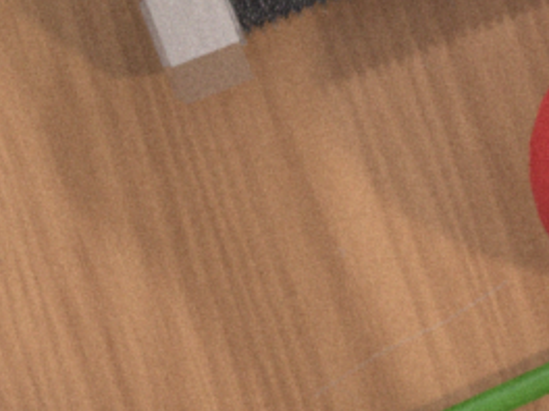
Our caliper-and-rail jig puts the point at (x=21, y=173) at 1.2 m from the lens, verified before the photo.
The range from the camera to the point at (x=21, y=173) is 1.2 m.
